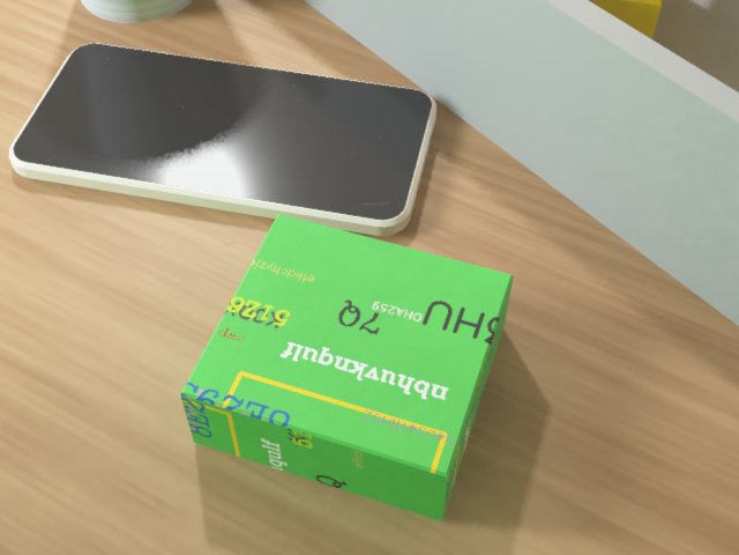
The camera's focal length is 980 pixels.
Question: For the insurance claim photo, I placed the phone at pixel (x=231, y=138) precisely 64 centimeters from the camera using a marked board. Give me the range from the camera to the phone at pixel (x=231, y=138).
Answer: 64 centimeters.

